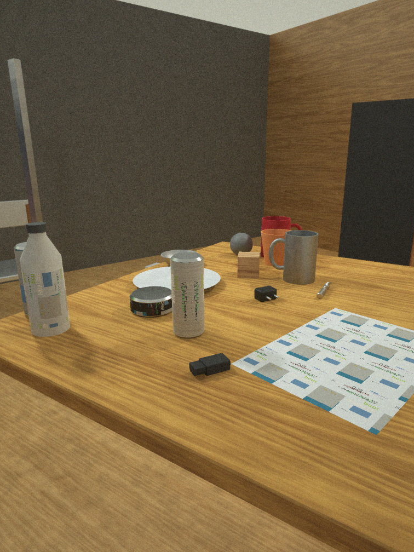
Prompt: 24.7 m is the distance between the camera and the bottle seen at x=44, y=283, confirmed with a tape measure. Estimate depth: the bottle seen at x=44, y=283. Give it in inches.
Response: 24.7 m can't be right. It looks like about 24.7 in.

